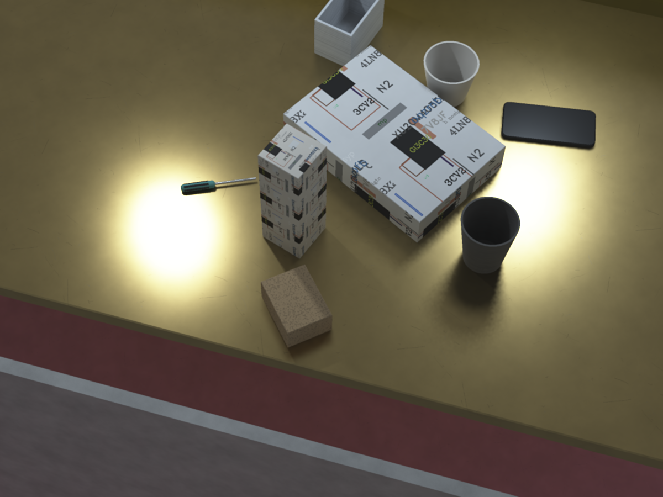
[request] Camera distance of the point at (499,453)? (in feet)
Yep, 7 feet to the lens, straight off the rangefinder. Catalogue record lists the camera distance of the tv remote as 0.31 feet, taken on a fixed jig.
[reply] 7 feet
